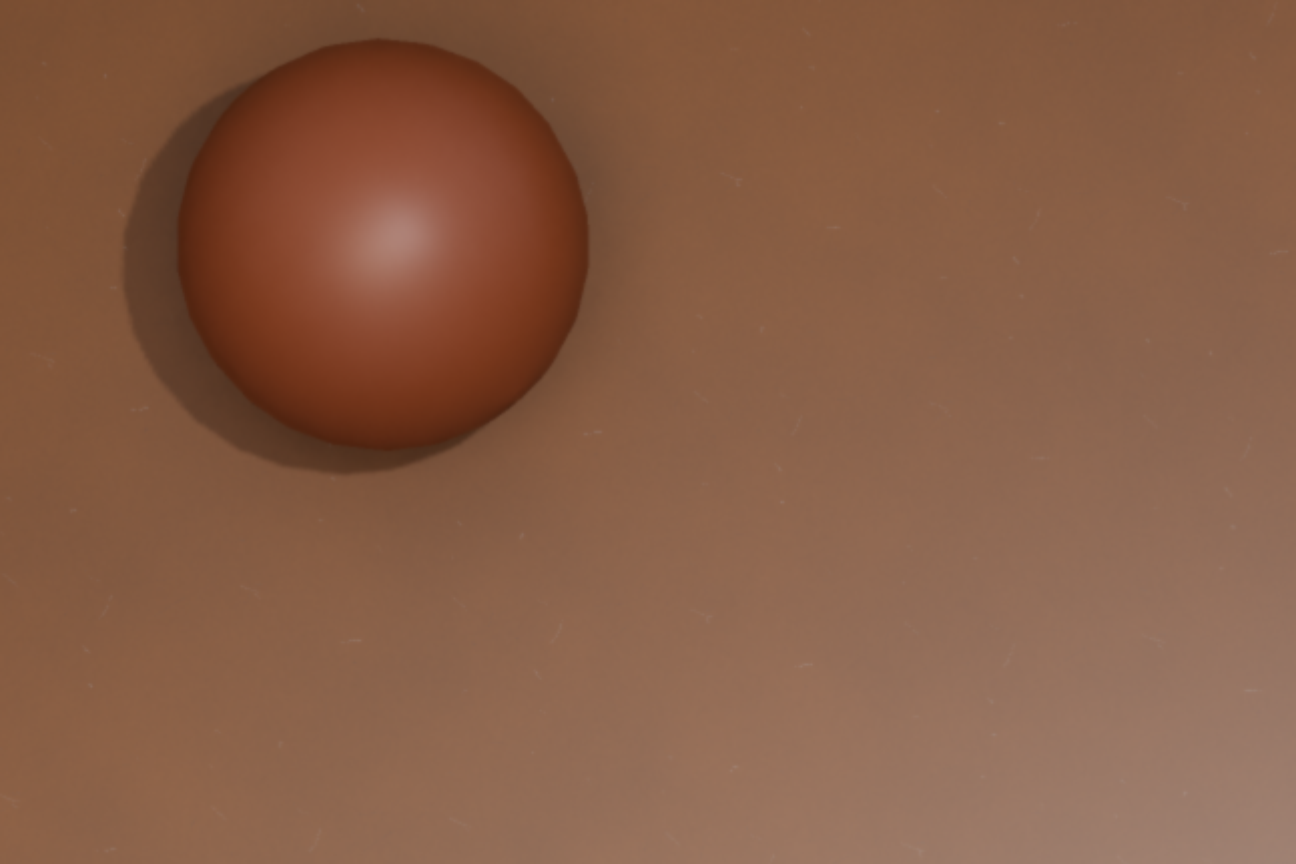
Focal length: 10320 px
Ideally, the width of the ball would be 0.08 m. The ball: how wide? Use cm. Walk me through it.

Distance from the camera ~ 166.1 cm
Edges: (179, 244), (586, 244)
Size in pixels = 586 - 179 = 407 px
Actual size = distance from the camera * size in pixels / focal length = 166.1 * 407 / 10320 = 6.6 cm
